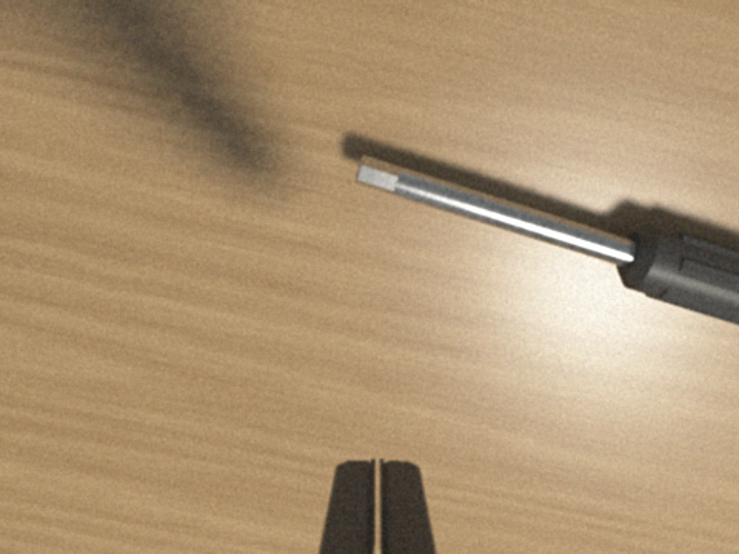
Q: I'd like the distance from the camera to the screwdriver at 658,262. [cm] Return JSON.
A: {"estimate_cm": 17.1}
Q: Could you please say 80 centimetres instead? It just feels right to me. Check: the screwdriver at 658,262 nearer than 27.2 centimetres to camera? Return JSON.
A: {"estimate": true}
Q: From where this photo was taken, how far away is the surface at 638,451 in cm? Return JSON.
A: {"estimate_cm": 21.4}
